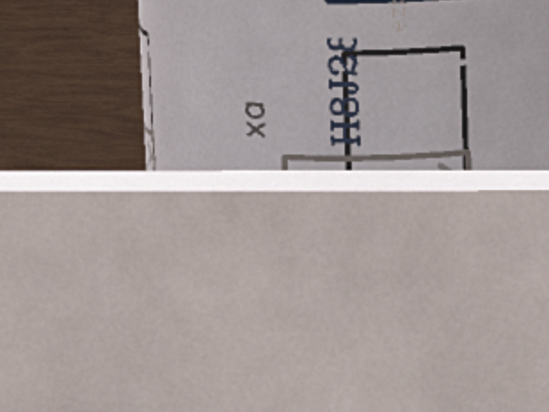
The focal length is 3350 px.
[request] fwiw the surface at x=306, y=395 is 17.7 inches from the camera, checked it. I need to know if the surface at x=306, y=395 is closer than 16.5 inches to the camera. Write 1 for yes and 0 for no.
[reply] 0
